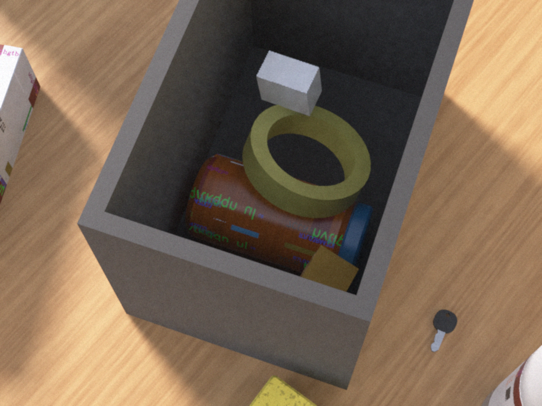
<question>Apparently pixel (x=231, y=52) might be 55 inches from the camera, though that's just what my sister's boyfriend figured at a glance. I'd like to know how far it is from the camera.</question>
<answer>33.1 inches</answer>
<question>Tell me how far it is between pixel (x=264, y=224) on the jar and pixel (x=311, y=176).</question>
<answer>4.3 inches</answer>
